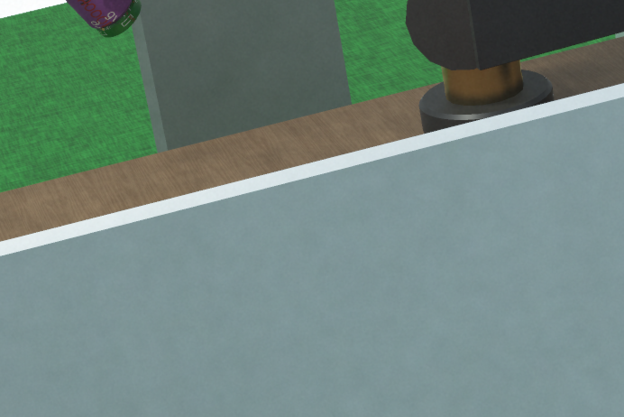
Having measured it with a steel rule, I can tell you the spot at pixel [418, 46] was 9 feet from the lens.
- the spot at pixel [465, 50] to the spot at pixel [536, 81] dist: 0.4 feet
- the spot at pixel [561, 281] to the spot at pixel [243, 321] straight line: 0.7 feet
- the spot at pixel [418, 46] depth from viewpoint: 9 feet
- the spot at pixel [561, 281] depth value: 4.9 feet
